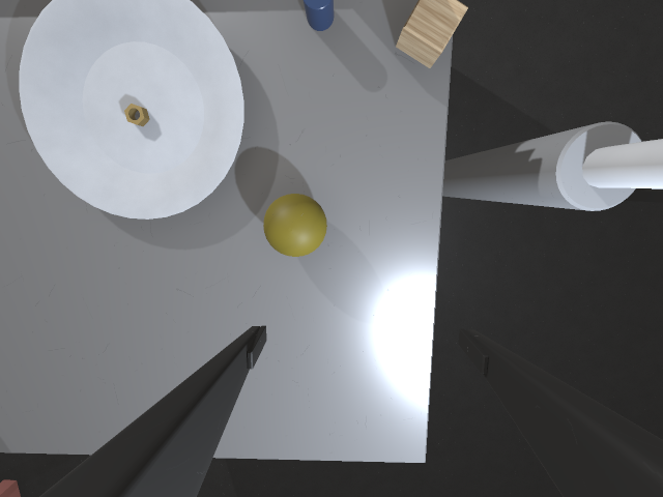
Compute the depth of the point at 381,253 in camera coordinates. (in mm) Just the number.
365
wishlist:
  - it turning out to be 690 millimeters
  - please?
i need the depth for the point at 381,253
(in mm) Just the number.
365
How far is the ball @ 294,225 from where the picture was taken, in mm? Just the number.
295
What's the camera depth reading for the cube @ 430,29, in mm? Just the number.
280
